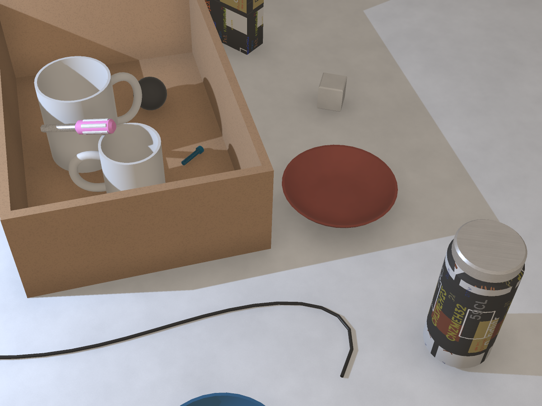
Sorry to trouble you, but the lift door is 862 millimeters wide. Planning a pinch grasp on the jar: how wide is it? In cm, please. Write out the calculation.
Depth ≈ 68.5 cm
Opposite edges: (438, 279), (509, 307)
Size in the image = √((509 - 438)² + (307 - 279)²) = 76 px
Focal length ≈ 770 px
Physical size = depth × size in the image / focal length = 68.5 × 76 / 770 = 6.8 cm
